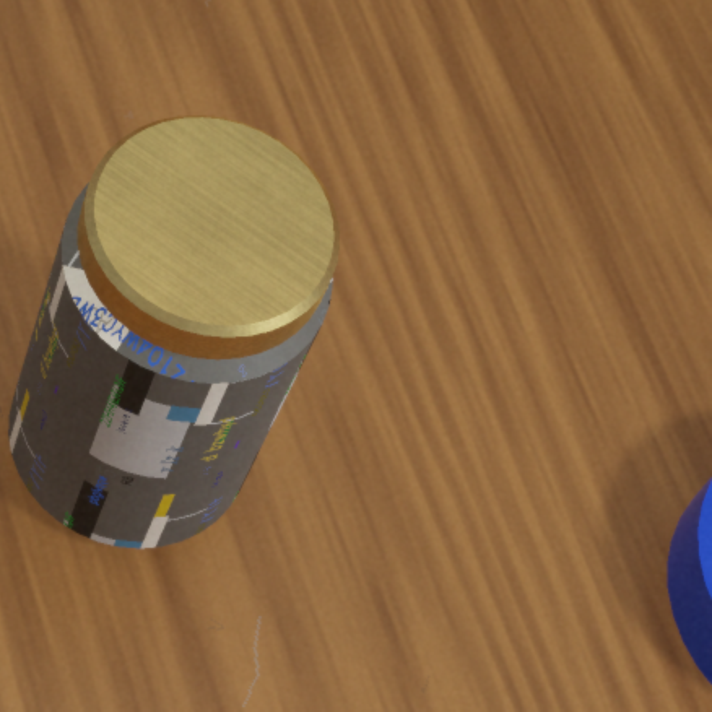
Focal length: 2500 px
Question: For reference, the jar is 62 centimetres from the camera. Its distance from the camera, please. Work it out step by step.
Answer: Depth: about 62.0 cm (your figure)
Answer: 62.0 cm
